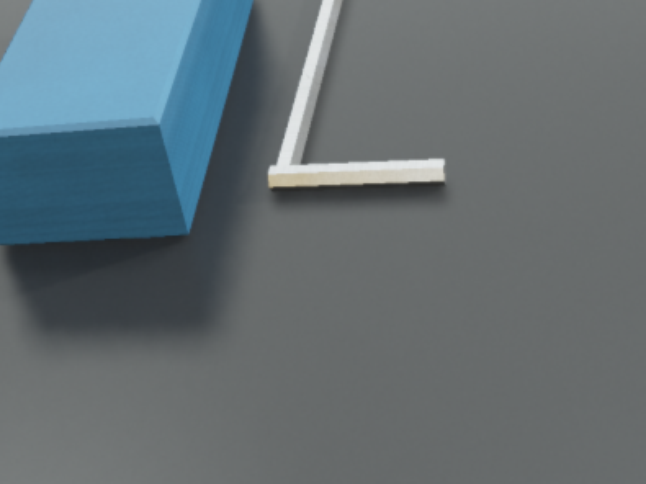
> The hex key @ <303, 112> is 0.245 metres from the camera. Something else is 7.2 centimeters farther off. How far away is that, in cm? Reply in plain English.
That comes to 31.7 centimeters.
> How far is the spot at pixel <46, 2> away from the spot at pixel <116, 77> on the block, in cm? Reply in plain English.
I get 3.5 centimeters.
